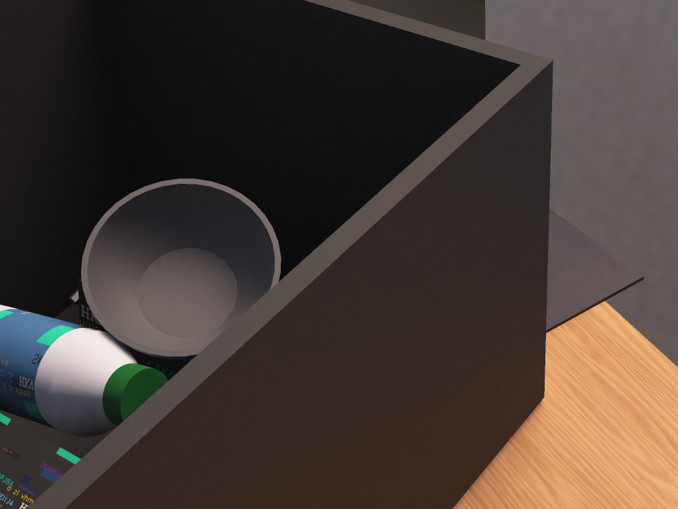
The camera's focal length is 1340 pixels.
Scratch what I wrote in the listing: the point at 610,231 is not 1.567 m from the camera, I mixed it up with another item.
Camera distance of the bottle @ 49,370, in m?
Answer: 0.627 m.
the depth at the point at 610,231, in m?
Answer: 1.388 m.
